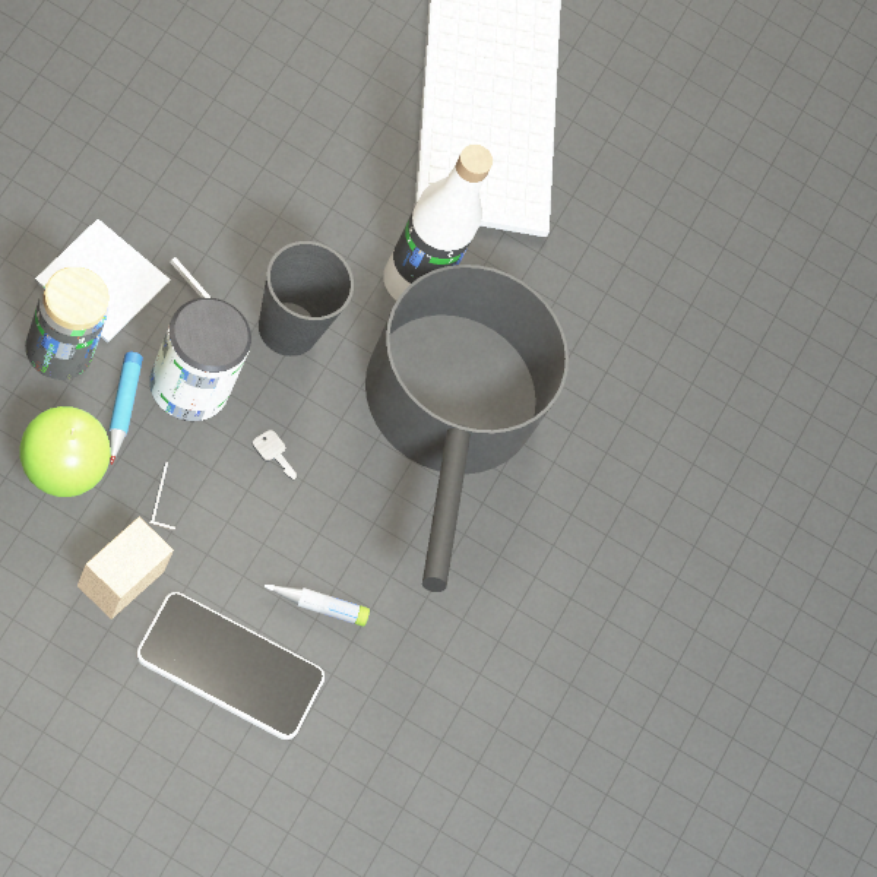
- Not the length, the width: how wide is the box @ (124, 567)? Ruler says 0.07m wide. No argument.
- 0.07m
